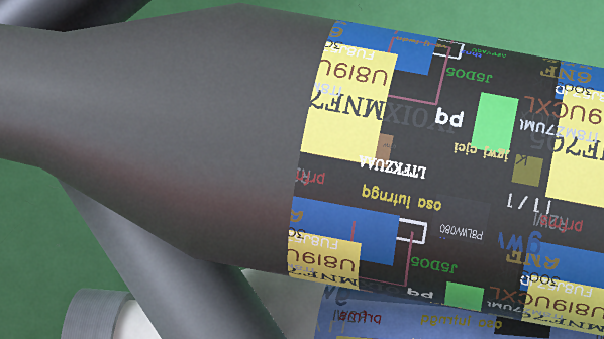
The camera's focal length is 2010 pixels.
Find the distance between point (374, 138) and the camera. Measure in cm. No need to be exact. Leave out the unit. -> 43
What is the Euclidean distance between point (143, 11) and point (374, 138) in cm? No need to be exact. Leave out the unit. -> 21
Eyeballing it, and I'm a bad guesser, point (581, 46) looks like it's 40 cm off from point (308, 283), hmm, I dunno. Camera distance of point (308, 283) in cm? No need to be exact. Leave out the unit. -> 50
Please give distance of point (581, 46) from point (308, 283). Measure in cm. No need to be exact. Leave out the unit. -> 14
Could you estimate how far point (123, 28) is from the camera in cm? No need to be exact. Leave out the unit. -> 46
